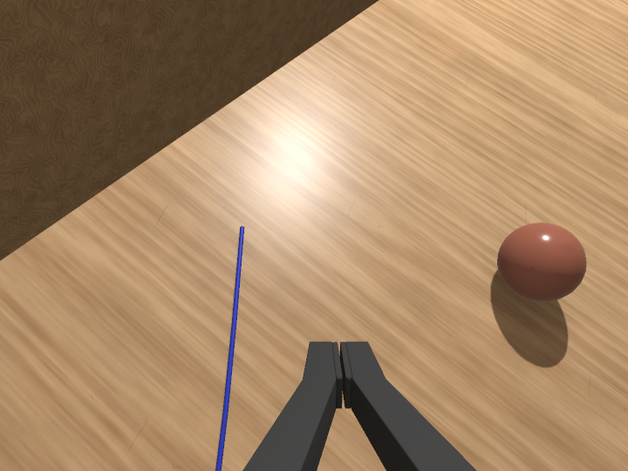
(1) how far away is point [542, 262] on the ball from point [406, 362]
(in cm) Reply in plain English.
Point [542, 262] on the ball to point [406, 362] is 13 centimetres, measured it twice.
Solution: Between point [542, 262] on the ball and point [406, 362], the distance is 13 centimetres.
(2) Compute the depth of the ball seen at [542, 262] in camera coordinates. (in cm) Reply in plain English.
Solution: The z-distance from the camera to the ball seen at [542, 262] is 33.5 centimetres.
